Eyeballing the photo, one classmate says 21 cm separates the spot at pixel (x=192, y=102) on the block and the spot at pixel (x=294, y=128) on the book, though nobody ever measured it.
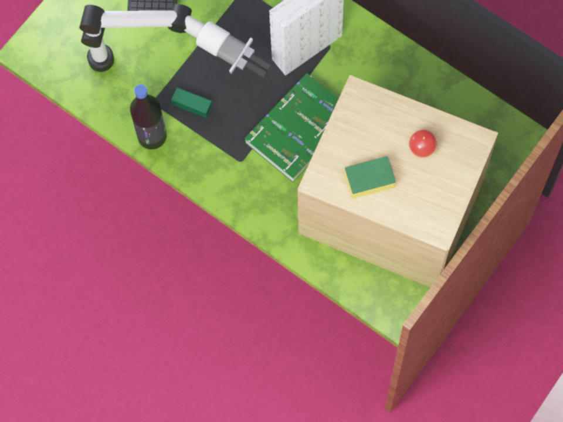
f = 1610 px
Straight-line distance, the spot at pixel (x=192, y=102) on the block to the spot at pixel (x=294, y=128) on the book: 27 cm.
